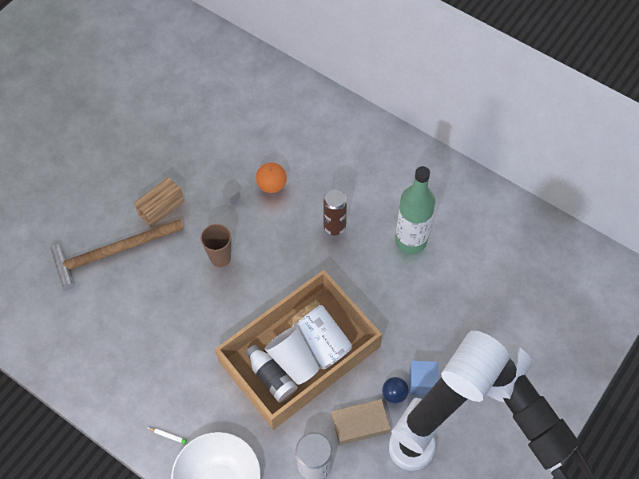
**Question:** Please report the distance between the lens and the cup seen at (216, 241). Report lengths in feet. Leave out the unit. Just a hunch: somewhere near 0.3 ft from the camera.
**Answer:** 7

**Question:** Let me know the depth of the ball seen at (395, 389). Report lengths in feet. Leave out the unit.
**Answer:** 6.4

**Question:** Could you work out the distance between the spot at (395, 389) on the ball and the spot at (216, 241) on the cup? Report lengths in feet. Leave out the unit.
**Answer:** 1.8

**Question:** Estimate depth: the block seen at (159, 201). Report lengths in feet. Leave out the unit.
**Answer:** 7.1

